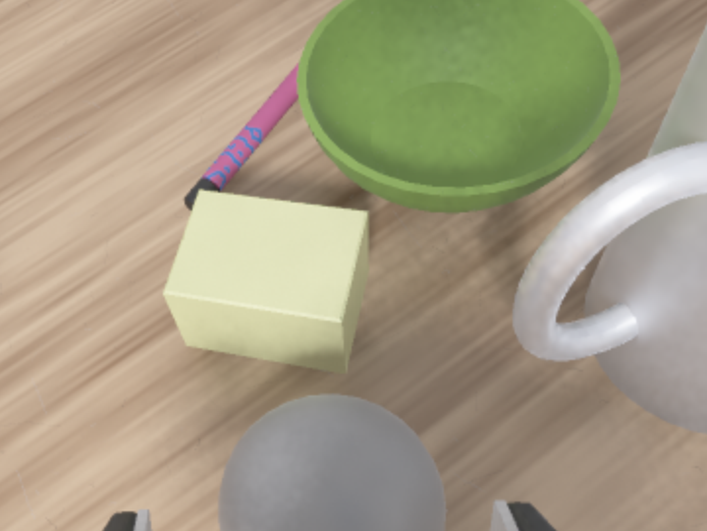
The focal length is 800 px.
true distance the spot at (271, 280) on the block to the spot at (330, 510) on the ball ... 8 centimetres
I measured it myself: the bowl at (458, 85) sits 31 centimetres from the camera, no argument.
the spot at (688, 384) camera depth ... 22 centimetres
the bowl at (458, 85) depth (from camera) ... 31 centimetres
